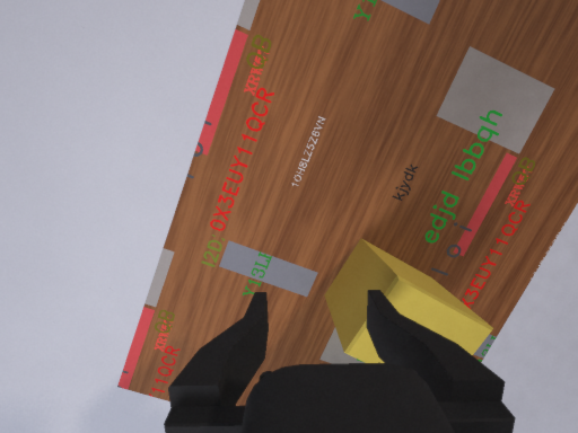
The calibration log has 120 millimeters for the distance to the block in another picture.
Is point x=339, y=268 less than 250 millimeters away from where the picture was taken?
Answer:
yes
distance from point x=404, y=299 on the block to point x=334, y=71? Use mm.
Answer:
138 millimeters
